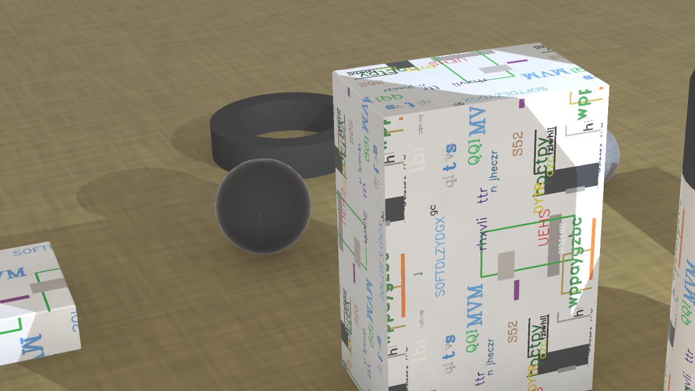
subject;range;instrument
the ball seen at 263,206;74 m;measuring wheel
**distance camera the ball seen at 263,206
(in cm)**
I think there's been a mix-up: it looks like 74 cm, not 74 m.

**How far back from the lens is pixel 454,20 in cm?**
roughly 120.1 cm

